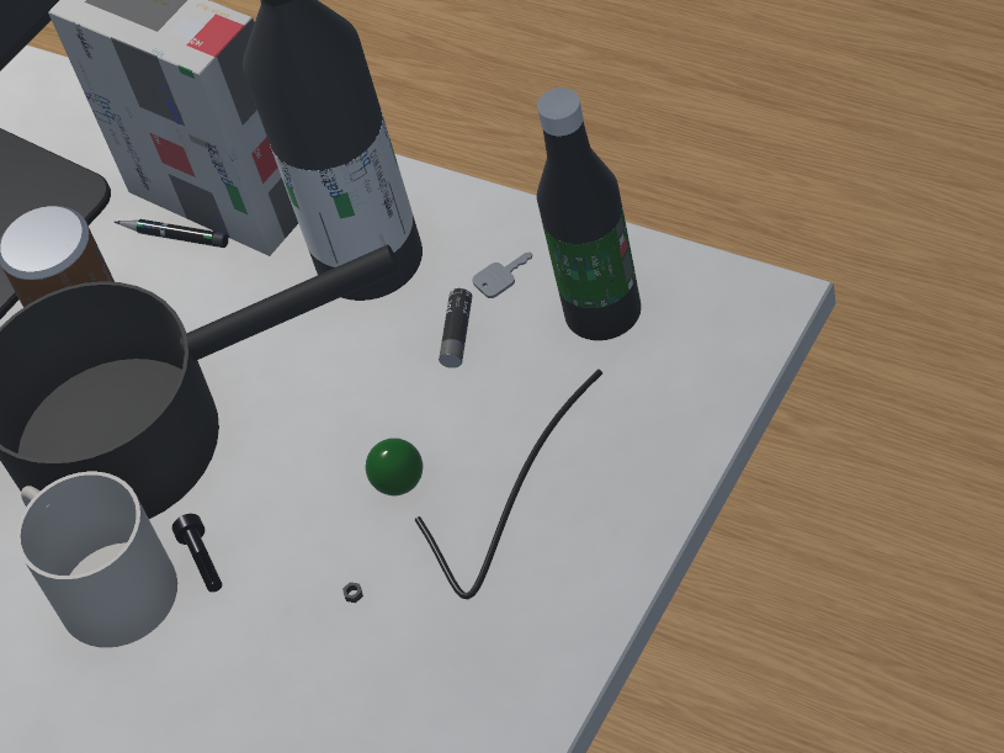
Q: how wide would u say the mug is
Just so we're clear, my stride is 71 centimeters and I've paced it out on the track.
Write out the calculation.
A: Distance ≈ 162.2 cm
Edge pixels: (39, 585), (151, 526)
Apparent size = √((151 − 39)² + (585 − 526)²) = 127 px
Focal length ≈ 2300 px
Physical size = distance × apparent size ÷ focal length = 162.2 × 127 ÷ 2300 = 9.0 cm
